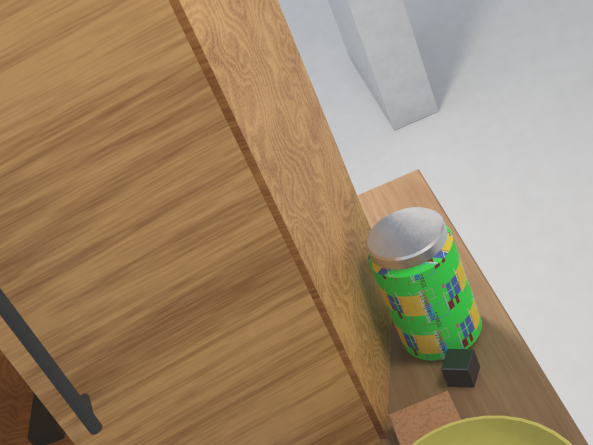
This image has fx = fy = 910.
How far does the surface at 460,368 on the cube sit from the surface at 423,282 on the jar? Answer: 91 mm
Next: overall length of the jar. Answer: 147 mm
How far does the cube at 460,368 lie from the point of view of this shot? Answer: 869 mm
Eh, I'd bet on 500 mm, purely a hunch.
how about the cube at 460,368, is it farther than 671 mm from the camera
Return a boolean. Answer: true
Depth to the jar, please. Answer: 856 mm
